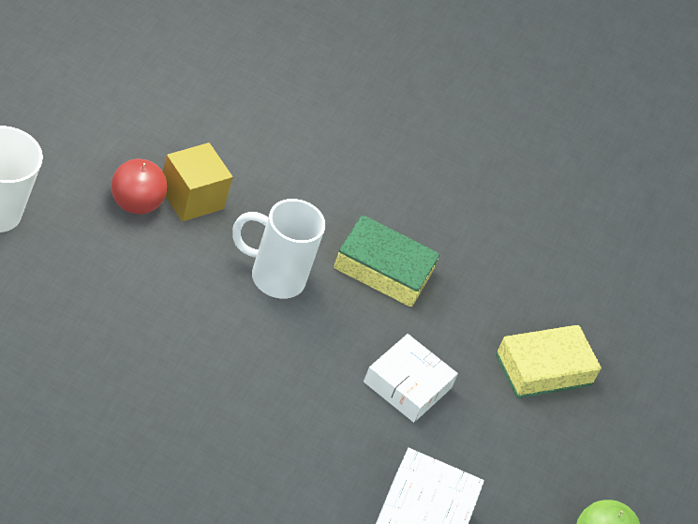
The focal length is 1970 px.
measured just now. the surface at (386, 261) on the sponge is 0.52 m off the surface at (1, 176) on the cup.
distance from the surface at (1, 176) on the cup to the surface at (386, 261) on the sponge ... 0.52 m
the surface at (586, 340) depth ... 2.63 m
